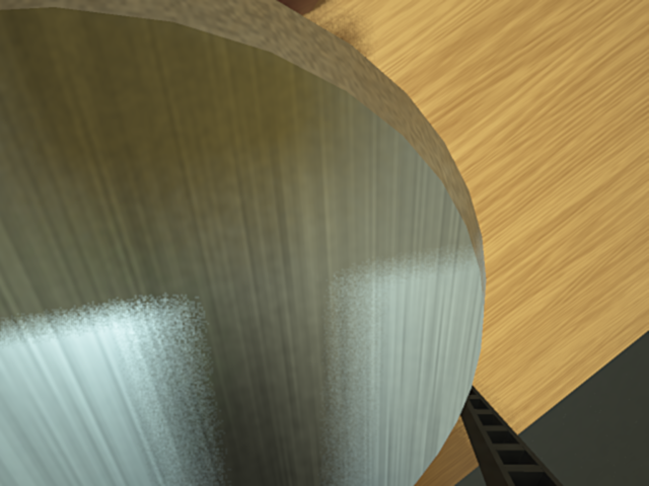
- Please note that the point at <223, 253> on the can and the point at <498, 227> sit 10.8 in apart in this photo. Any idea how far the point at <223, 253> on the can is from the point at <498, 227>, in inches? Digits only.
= 10.8
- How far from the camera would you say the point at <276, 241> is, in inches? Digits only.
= 1.1
